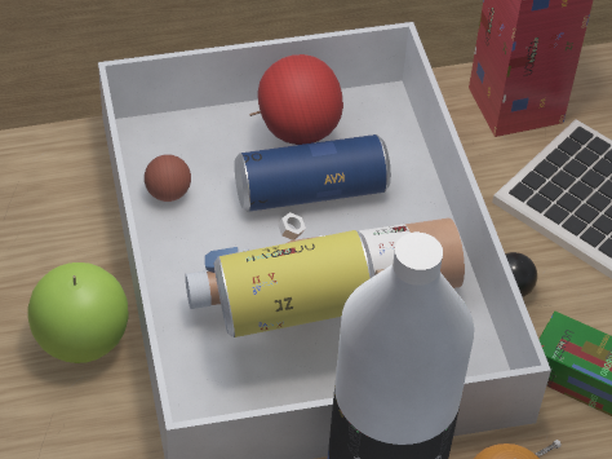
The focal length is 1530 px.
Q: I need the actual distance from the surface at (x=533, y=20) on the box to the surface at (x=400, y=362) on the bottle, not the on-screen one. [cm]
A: Around 46.5 cm
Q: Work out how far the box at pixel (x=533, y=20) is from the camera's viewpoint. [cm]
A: Around 133.7 cm
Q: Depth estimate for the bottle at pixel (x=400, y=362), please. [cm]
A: Around 98 cm
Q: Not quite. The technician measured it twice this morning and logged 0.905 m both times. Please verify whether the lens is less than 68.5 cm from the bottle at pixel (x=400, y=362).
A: Nope
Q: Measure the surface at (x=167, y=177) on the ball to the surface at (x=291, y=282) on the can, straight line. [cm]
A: Around 19 cm
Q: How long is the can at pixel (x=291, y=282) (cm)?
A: Around 11.3 cm
